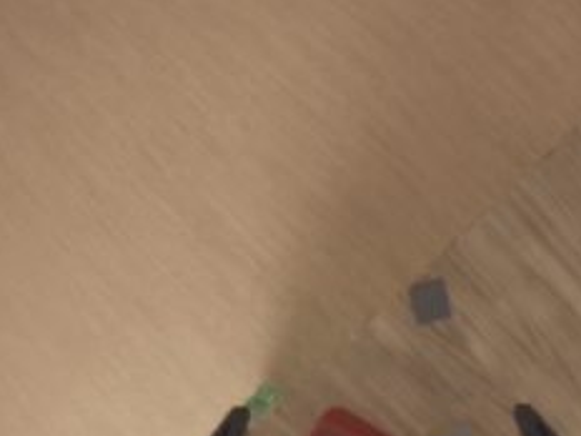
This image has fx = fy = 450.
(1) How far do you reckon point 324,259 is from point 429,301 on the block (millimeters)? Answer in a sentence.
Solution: I get 700 mm.
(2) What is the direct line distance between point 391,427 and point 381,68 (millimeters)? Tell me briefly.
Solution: Around 809 mm, point to point.
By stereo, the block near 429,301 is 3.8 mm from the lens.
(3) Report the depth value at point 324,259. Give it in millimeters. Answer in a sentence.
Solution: It's about 1086 mm away.
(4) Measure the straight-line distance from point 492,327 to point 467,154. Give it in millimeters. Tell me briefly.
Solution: ~641 mm
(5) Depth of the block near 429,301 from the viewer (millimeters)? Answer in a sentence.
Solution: Roughly 387 mm. The 3.8 mm figure must have the wrong number or unit.
